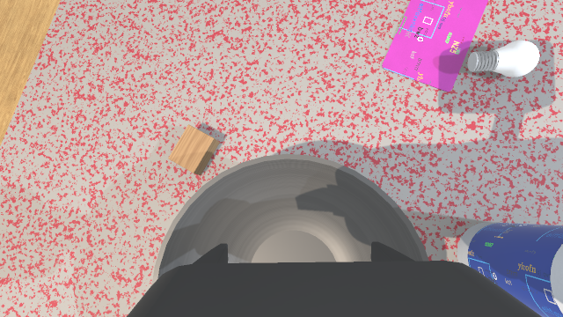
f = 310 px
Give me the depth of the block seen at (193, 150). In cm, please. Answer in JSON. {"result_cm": 23}
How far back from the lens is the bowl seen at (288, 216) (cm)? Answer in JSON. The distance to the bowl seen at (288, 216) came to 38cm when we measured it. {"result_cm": 38}
